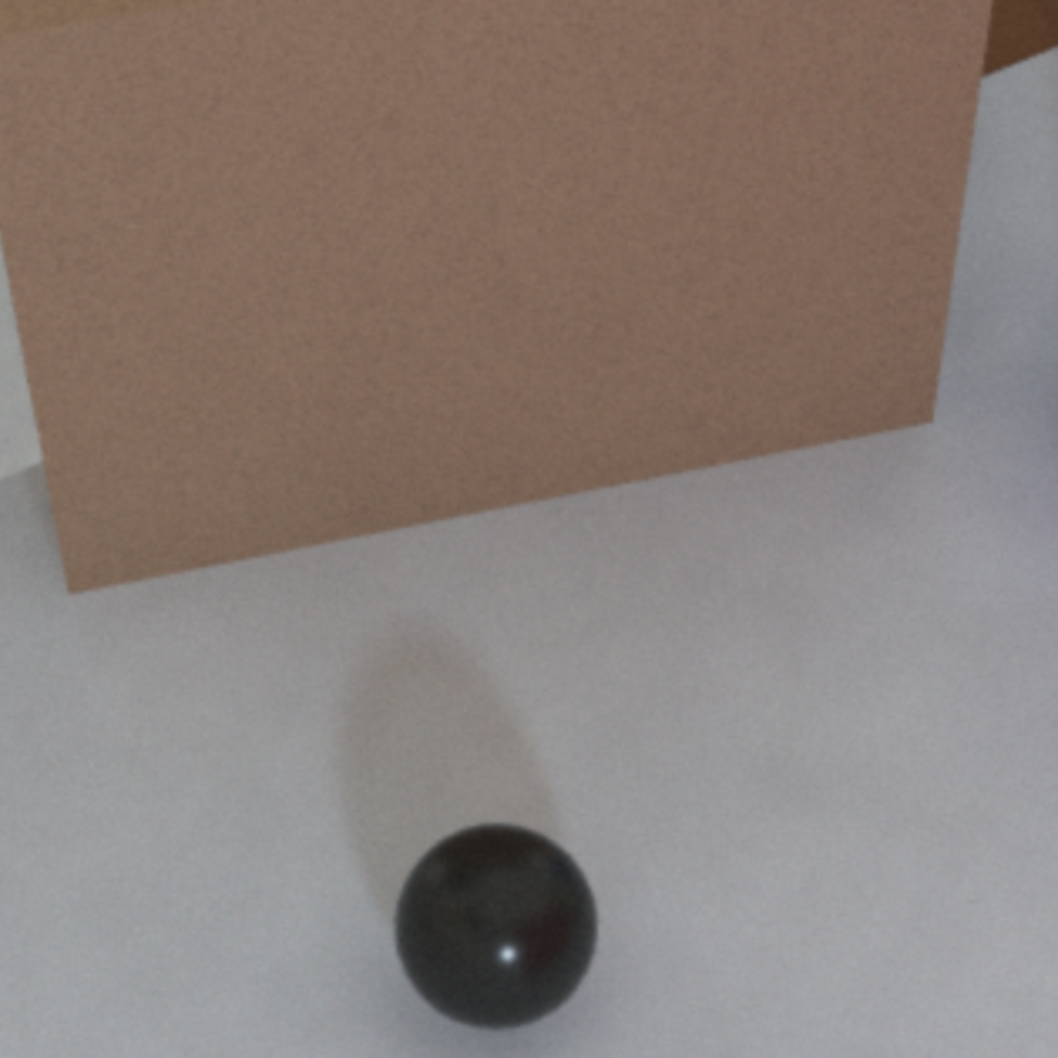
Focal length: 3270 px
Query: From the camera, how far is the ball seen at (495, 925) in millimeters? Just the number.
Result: 812
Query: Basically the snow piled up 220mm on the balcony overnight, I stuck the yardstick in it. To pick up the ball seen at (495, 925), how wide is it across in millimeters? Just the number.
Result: 51
